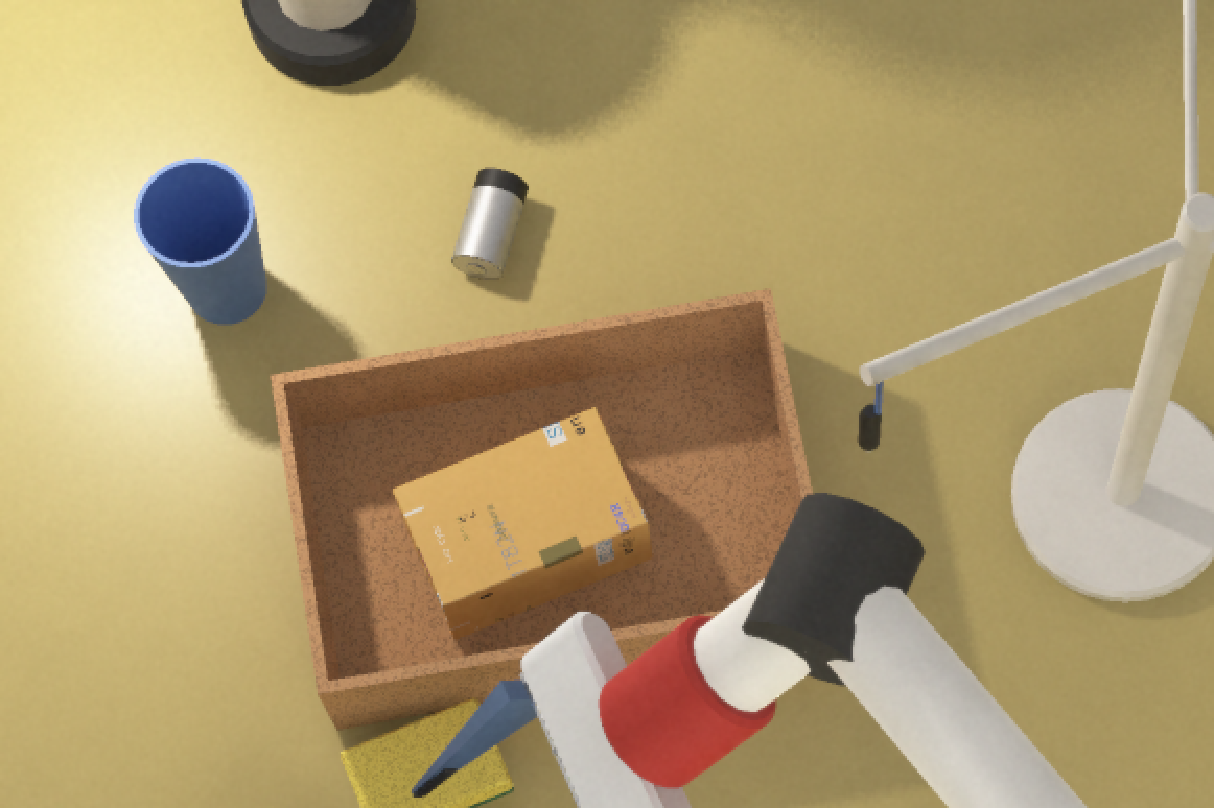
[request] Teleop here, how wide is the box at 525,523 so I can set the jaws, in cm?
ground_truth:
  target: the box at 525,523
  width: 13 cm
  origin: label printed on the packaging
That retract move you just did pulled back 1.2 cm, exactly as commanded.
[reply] 13
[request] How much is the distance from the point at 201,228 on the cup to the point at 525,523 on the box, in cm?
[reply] 29
